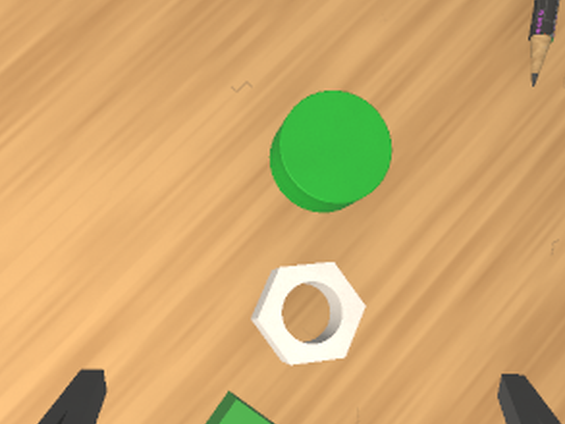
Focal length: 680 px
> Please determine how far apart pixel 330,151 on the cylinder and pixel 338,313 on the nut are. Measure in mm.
55
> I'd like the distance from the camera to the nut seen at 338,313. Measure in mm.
232
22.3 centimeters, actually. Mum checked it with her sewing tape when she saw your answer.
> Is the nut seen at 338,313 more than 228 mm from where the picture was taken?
No
